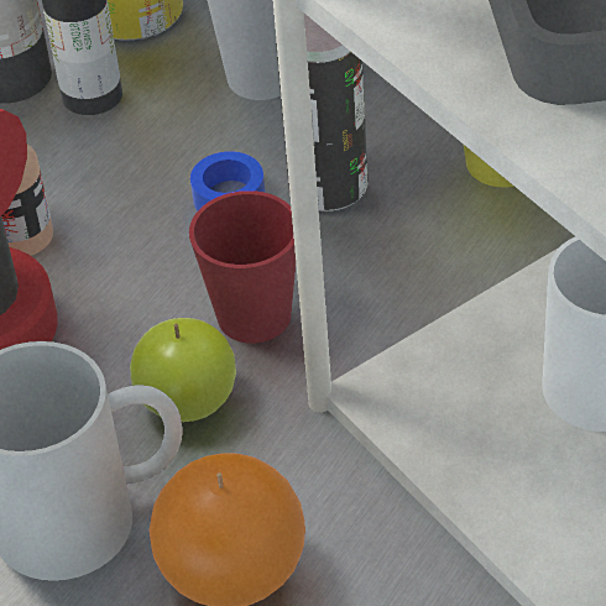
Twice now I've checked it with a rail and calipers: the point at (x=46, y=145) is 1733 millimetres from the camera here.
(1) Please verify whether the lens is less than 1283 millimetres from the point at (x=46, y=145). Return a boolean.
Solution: False
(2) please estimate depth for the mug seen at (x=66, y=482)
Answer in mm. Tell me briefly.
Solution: It's 1320 millimetres away.
